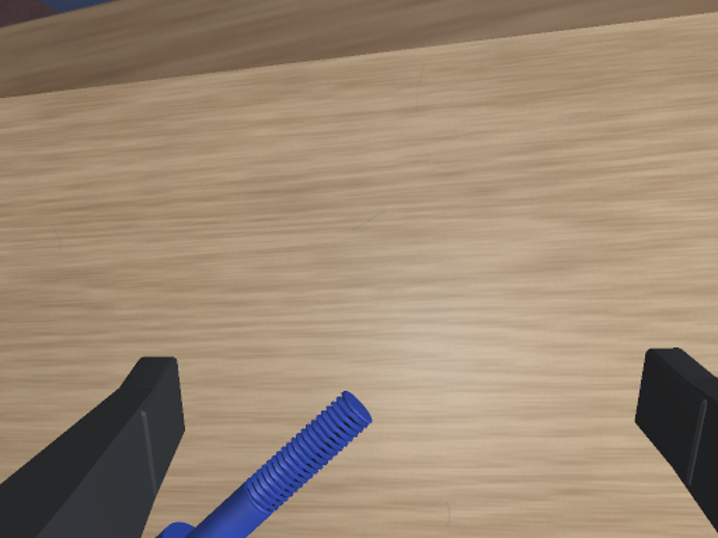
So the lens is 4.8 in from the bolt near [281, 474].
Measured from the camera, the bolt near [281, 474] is 4.8 in away.
